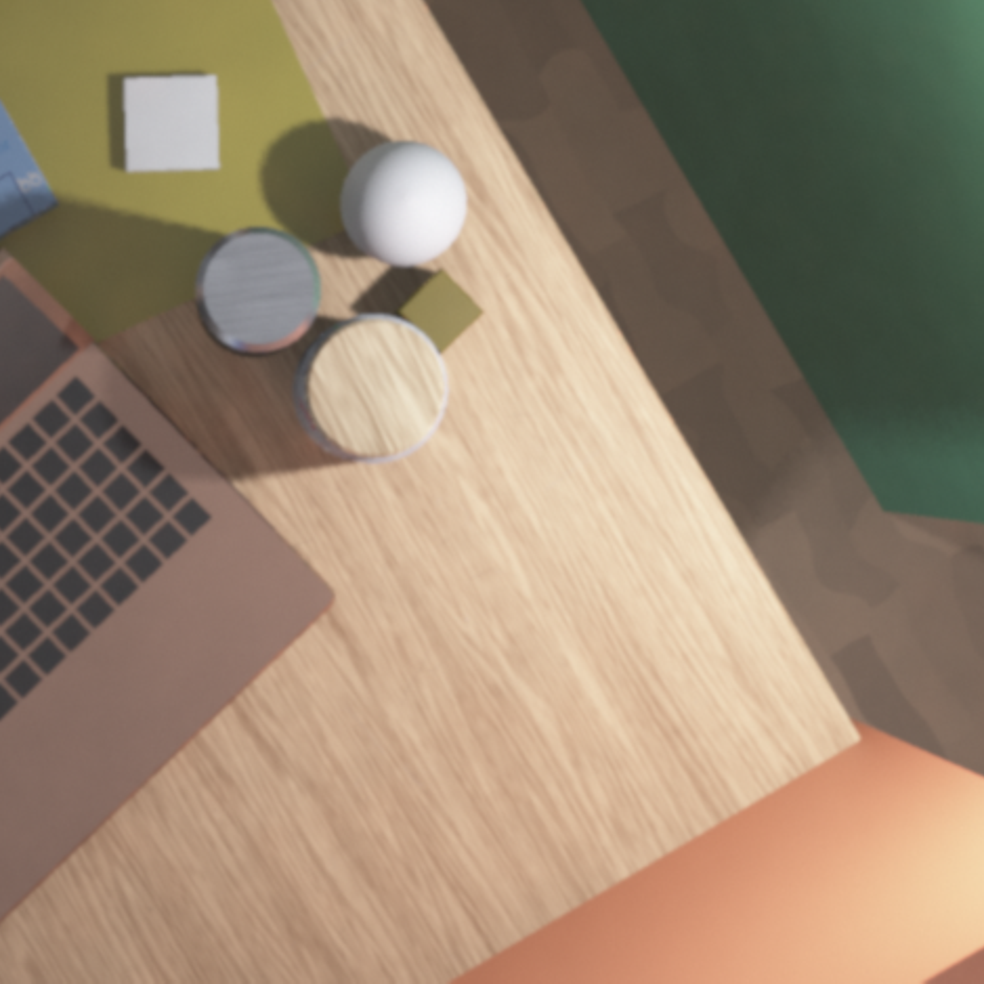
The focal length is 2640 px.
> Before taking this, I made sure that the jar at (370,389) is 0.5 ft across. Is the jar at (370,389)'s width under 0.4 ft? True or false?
False
